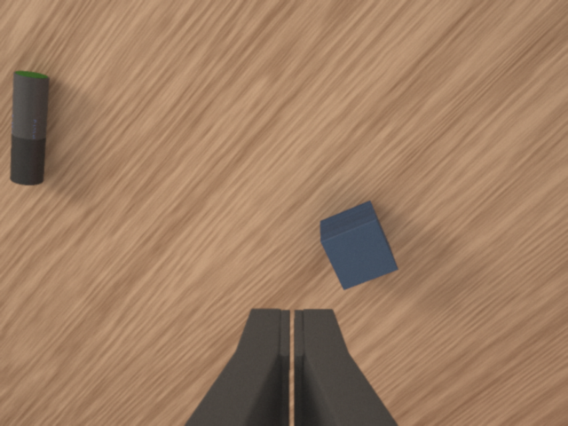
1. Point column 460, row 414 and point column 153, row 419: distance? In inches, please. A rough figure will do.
7 inches
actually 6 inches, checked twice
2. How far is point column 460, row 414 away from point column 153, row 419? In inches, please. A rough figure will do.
6 inches
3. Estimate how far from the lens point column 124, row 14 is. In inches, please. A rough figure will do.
7 inches
